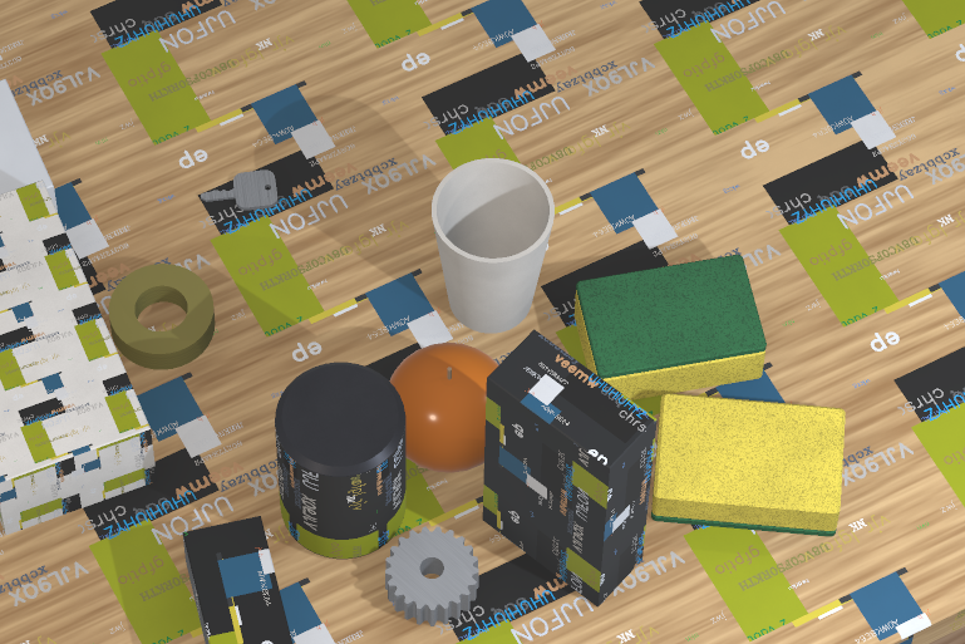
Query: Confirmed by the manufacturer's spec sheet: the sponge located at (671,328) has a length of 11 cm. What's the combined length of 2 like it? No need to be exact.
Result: 22 cm.
